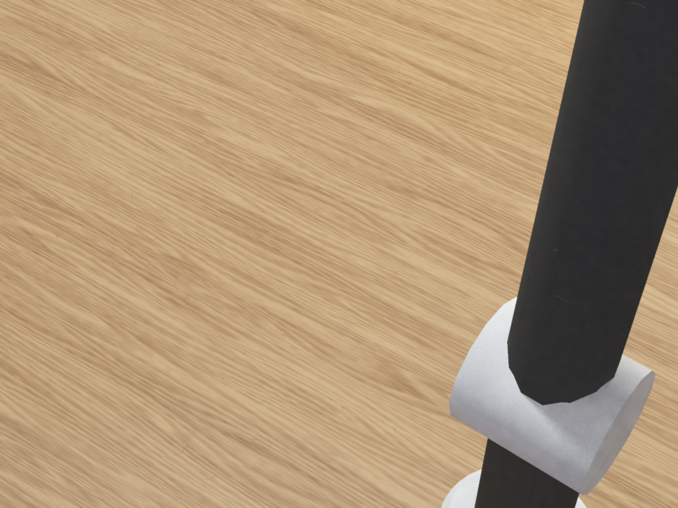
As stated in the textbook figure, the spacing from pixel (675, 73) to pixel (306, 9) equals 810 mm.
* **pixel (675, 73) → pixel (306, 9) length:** 810 mm.
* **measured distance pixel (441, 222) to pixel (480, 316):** 110 mm.
